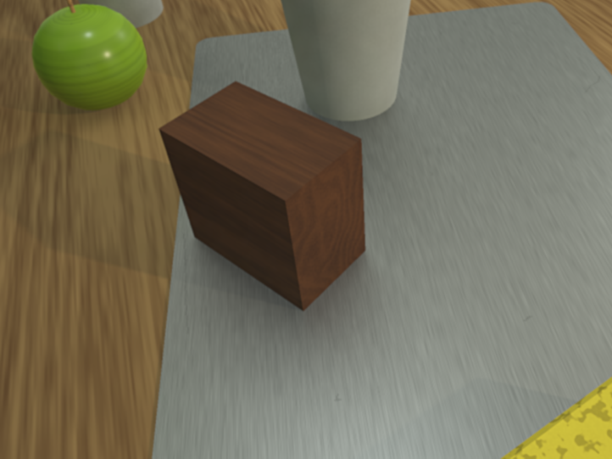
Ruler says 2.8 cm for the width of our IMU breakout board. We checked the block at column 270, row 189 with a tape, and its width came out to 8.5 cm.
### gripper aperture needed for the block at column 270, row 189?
8.5 cm

